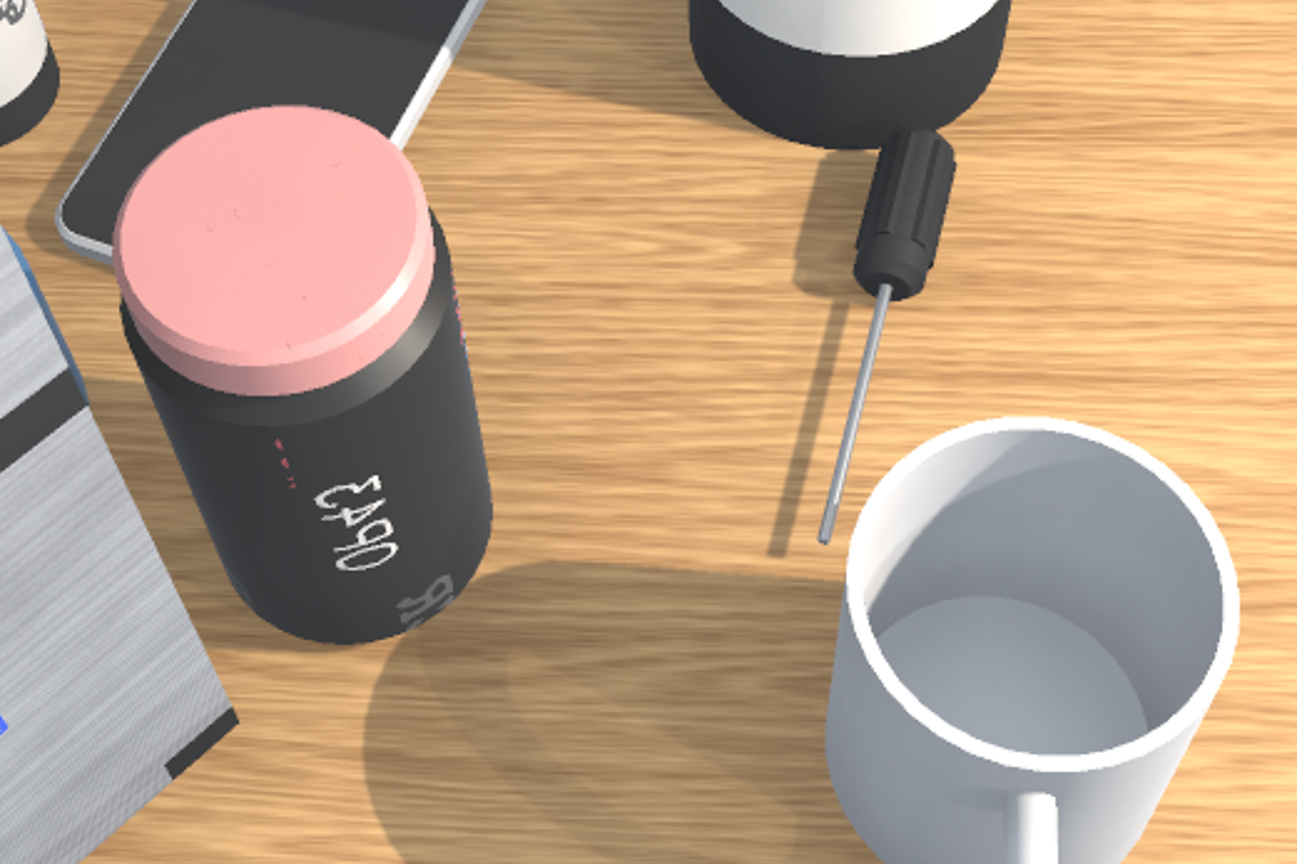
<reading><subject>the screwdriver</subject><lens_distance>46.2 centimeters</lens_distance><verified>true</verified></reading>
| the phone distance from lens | 51.7 centimeters. |
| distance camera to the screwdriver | 46.2 centimeters. |
